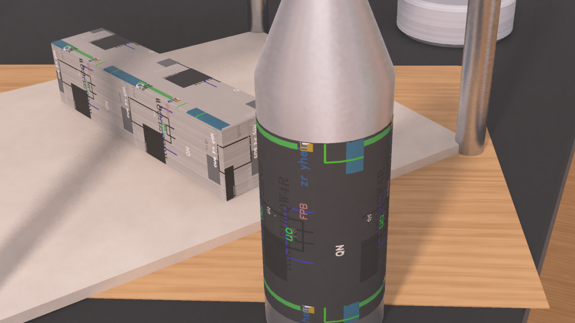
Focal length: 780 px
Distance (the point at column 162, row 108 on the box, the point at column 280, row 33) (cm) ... 17.6
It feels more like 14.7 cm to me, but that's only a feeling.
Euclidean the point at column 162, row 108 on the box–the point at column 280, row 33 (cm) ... 17.6
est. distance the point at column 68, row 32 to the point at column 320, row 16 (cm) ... 46.7
